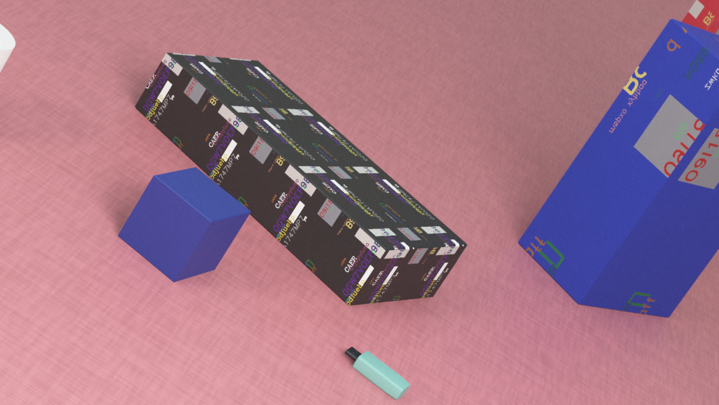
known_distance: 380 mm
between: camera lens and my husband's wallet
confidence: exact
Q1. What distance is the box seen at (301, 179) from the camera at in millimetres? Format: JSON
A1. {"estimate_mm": 1015}

